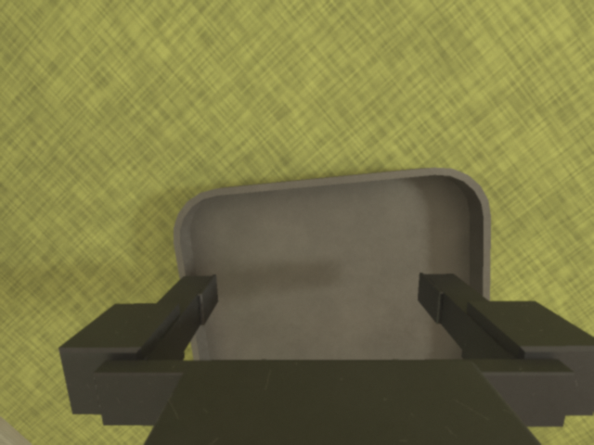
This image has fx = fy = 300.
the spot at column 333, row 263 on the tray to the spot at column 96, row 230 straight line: 14.7 centimeters
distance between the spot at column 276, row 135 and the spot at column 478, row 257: 13 centimeters
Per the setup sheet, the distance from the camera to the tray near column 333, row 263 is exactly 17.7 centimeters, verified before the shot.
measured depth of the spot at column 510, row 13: 15.3 centimeters
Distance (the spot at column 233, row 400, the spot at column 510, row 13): 21 centimeters
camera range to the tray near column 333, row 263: 17.7 centimeters
